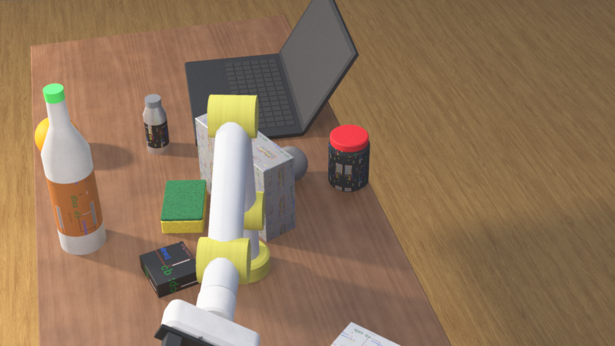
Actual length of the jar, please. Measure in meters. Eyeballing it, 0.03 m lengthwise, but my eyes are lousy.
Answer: 0.12
